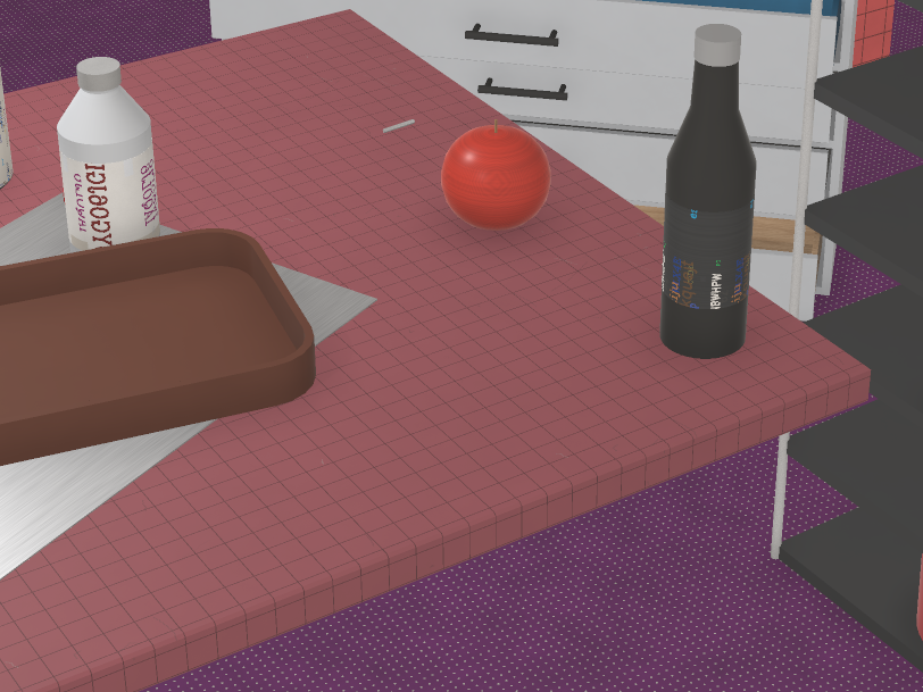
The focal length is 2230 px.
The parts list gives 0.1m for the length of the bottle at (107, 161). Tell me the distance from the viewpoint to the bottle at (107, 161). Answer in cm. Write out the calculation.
Physical span = 10.0 cm (from the question)
Endpoints: (96, 57), (116, 243)
Apparent span = √((116 - 96)² + (243 - 57)²) = 187 px
Distance = focal length · physical span / apparent span = 2230 · 10.0 / 187 = 119.3 cm
